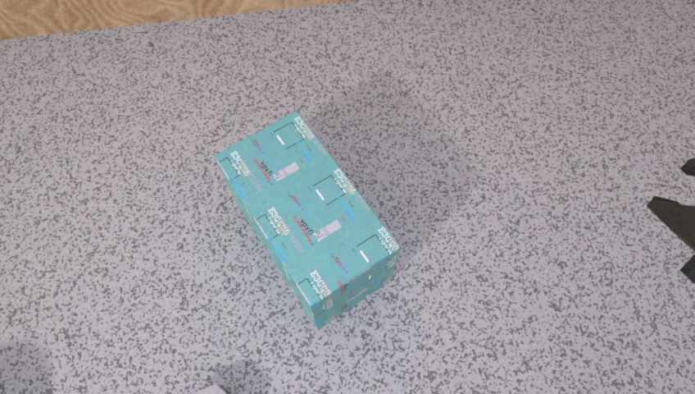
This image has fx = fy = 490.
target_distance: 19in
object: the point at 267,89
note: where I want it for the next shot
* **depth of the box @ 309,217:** 13in.
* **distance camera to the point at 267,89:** 18in.
